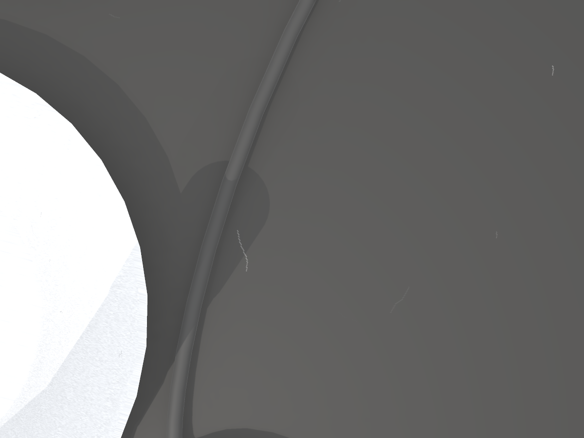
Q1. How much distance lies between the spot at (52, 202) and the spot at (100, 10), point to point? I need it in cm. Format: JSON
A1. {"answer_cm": 8.8}

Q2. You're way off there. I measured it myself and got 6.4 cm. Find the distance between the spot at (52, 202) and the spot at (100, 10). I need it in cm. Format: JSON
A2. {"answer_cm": 6.4}

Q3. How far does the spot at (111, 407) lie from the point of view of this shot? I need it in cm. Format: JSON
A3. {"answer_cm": 16.1}

